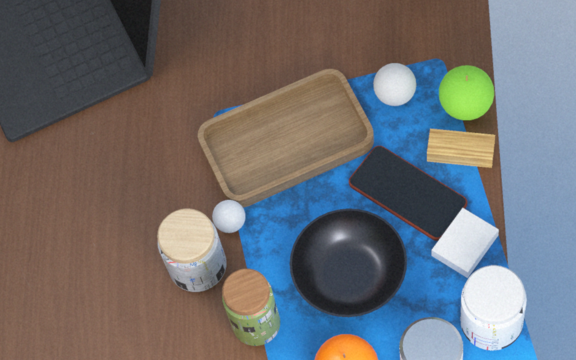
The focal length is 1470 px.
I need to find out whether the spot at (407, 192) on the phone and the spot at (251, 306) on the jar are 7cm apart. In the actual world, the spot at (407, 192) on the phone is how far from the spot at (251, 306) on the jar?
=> 29cm.
